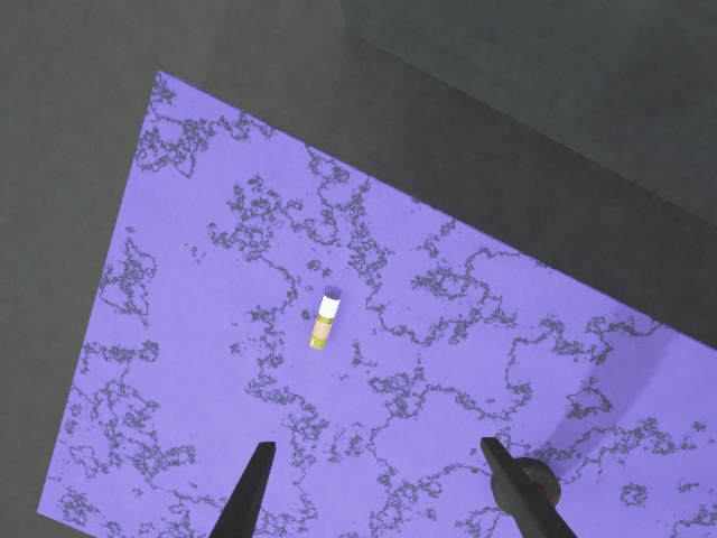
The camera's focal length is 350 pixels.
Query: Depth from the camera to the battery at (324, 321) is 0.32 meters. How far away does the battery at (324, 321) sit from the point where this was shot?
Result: 0.32 meters.
